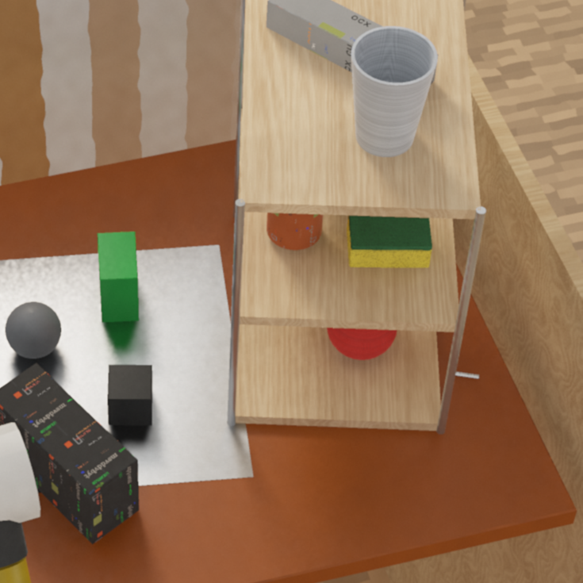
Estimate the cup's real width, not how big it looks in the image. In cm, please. Maybe 7 centimetres.
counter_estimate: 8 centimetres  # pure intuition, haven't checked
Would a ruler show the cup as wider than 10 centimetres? No
